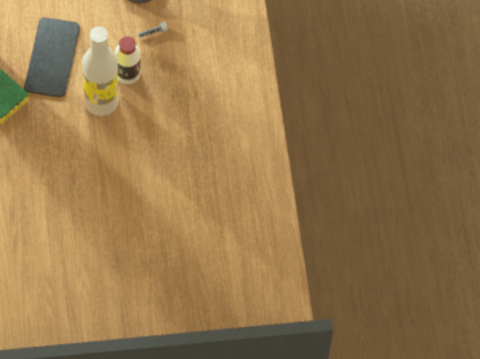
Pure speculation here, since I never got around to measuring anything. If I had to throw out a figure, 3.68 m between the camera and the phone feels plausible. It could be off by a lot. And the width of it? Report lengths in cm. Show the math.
Depth ≈ 409.4 cm
Opposite edges: (32, 53), (72, 61)
Span in the image = √((72 - 32)² + (61 - 53)²) = 41 px
Focal length ≈ 2310 px
Real span = depth × span in the image / focal length = 409.4 × 41 / 2310 = 7.3 cm
